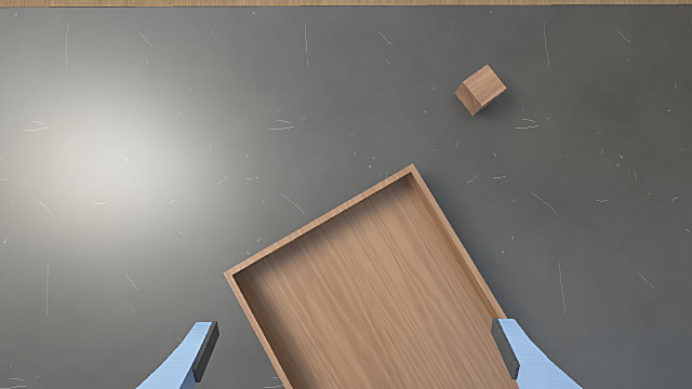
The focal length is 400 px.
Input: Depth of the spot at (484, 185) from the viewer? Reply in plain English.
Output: 28.9 cm or so.
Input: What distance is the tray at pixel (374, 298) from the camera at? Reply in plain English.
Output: It's about 27.7 cm away.
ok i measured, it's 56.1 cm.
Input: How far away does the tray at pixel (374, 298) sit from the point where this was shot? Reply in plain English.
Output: It's 56.1 cm.
